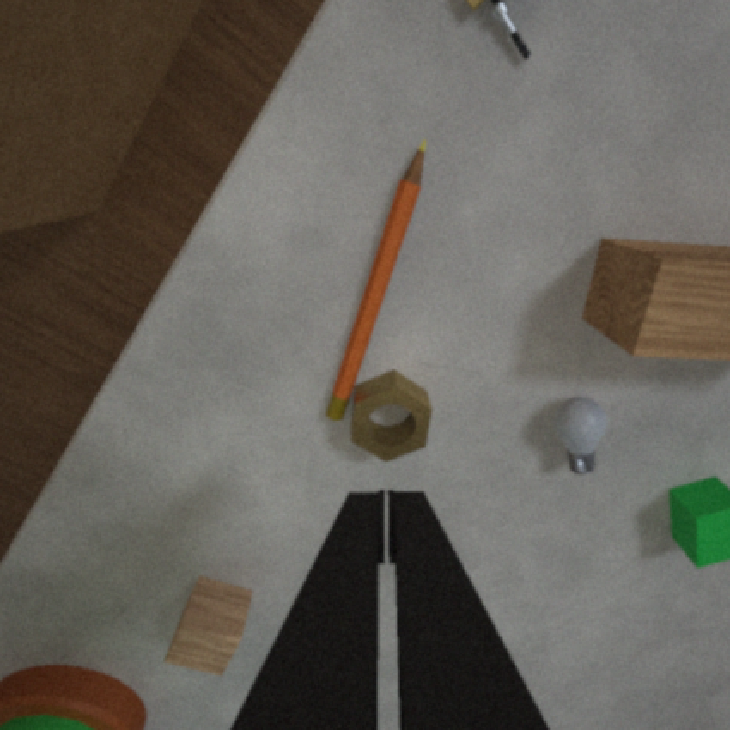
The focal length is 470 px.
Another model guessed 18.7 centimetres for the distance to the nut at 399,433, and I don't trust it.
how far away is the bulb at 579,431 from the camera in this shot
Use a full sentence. The range from the camera to the bulb at 579,431 is 19.3 centimetres.
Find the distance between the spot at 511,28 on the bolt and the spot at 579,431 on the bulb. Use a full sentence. The direct distance between the spot at 511,28 on the bolt and the spot at 579,431 on the bulb works out to 14.9 centimetres.
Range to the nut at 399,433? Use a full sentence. In camera coordinates, the nut at 399,433 has a depth of 20.7 centimetres.
